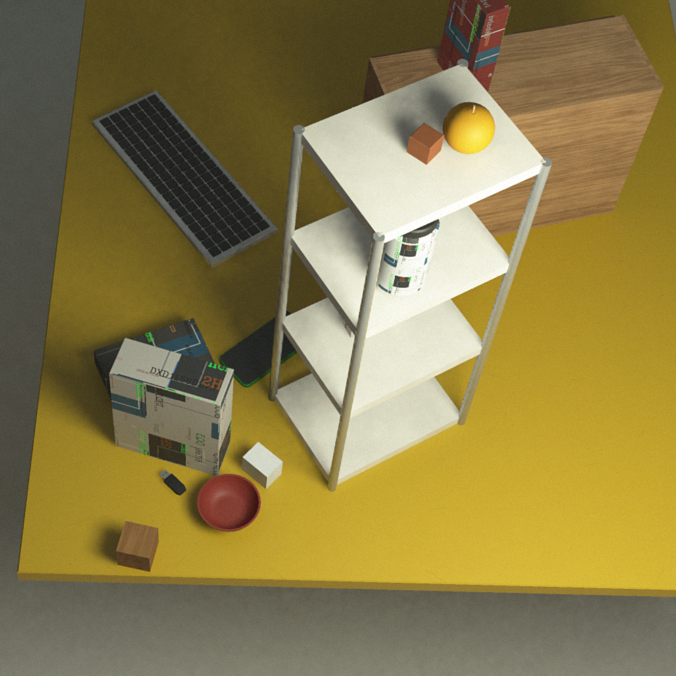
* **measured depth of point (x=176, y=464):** 2.1 m
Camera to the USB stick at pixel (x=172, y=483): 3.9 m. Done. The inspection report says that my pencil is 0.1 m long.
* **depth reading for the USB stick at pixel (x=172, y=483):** 3.9 m
